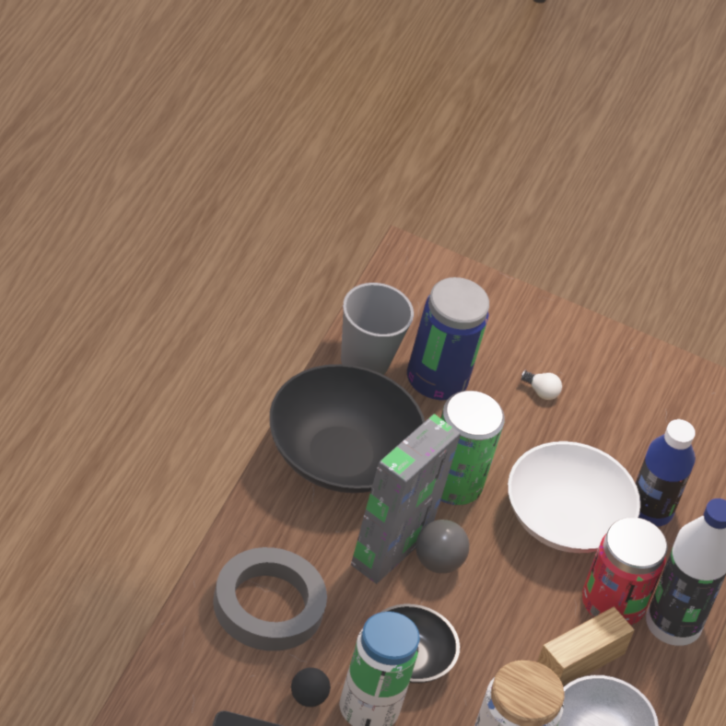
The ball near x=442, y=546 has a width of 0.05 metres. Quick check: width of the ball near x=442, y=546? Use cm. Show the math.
True size ≈ 5.0 cm (as stated)
There's nothing to calculate: the width is 5.0 cm.
